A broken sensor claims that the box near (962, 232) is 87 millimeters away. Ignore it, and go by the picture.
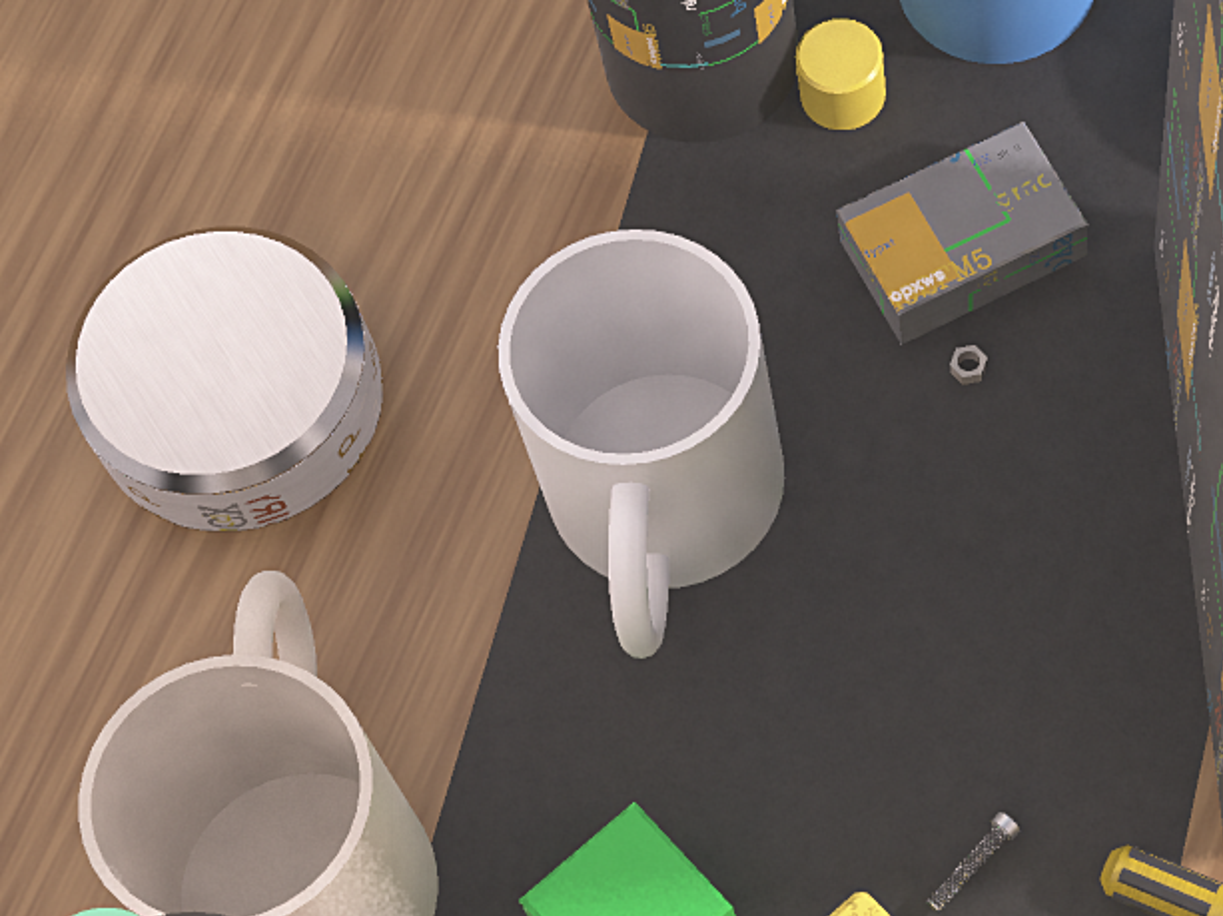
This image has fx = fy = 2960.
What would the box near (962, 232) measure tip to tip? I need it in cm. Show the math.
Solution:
Distance ≈ 86.2 cm
Edge pixels: (864, 279), (1061, 184)
Size in pixels = √((1061 - 864)² + (279 - 184)²) = 219 px
Physical size = distance · size in pixels / focal length = 86.2 · 219 / 2960 = 6.4 cm
